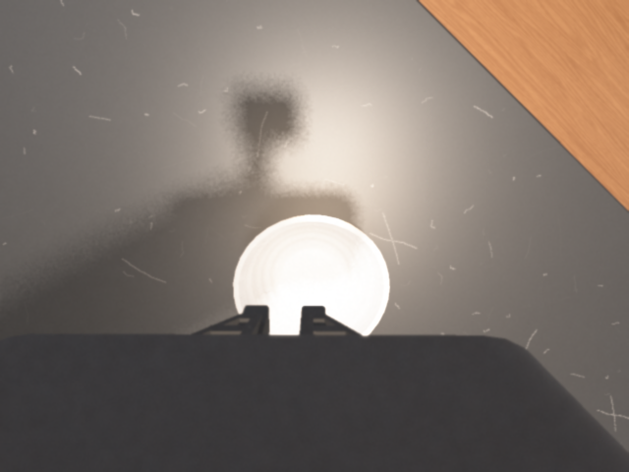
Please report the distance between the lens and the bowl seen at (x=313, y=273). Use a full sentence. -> The bowl seen at (x=313, y=273) has a depth from the camera of 23.1 cm.
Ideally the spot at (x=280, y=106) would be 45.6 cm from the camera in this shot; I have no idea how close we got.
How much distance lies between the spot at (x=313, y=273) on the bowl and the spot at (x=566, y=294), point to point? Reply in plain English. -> Straight-line distance, the spot at (x=313, y=273) on the bowl to the spot at (x=566, y=294): 18.9 cm.
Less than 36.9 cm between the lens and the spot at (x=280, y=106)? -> Yes
